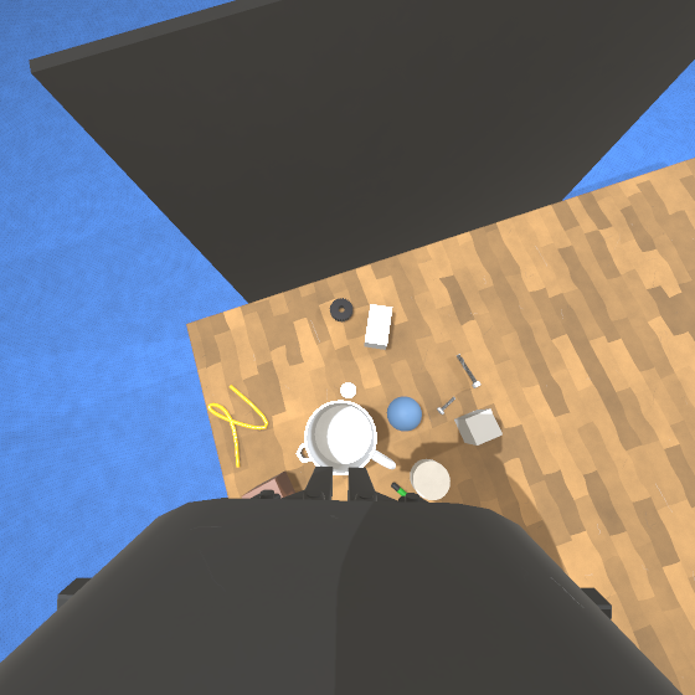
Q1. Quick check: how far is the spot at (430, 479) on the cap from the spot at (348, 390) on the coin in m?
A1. The straight-line distance between the spot at (430, 479) on the cap and the spot at (348, 390) on the coin is 0.17 meters.

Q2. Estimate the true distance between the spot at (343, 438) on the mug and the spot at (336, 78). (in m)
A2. In the real scene, the spot at (343, 438) on the mug and the spot at (336, 78) are separated by 0.539 meters, point to point.

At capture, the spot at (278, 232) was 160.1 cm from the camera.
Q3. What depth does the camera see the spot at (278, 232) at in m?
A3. Measured from the camera, the spot at (278, 232) is 1.601 meters away.

